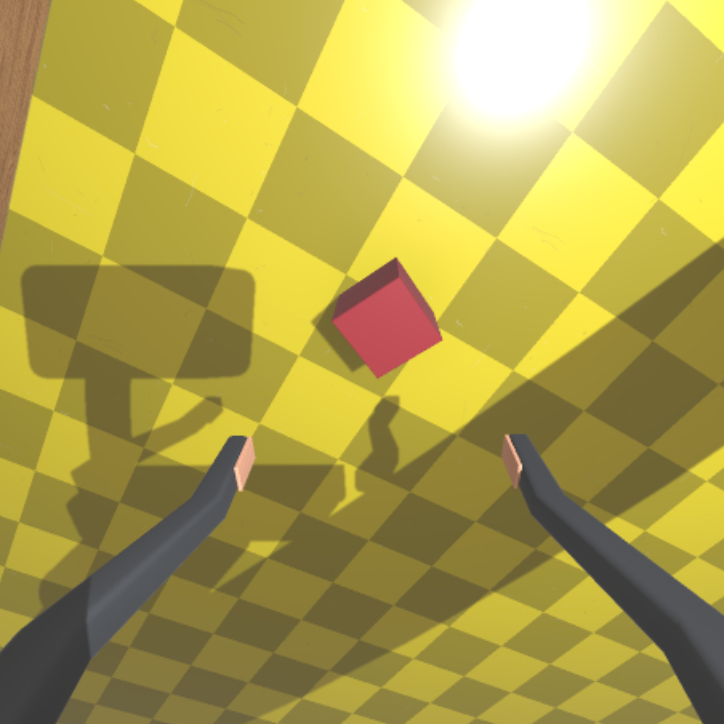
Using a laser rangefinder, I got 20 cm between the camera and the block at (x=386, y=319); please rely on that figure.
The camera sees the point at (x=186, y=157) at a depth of 20.6 cm.
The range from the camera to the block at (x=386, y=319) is 20 cm.
